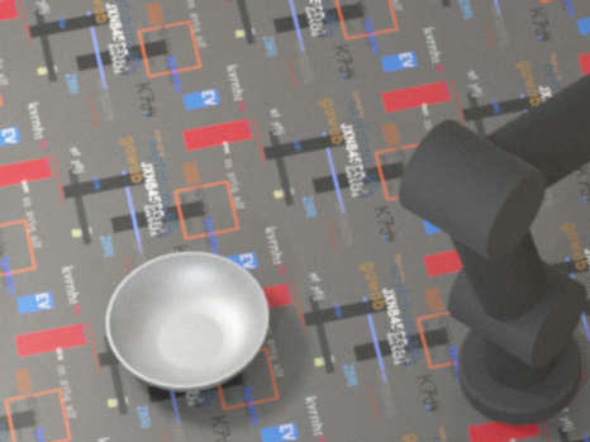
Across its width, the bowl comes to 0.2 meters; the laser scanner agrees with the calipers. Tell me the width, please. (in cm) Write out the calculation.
True size ≈ 20.0 cm (as stated)
So the width is 20.0 cm.
